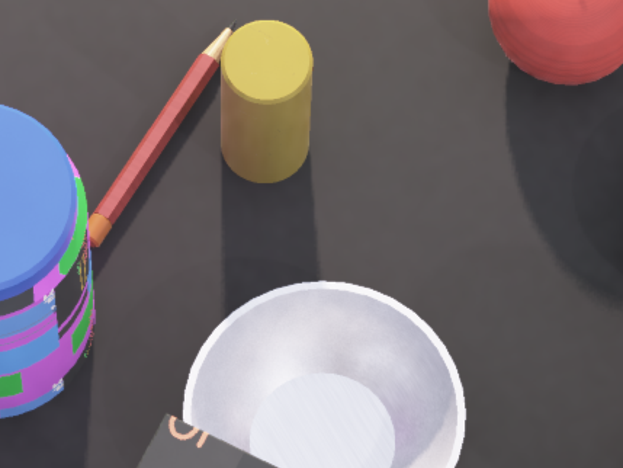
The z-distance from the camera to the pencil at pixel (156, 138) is 1.8 meters.
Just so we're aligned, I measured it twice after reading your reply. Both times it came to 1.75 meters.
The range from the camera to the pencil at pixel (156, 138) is 1.75 meters.
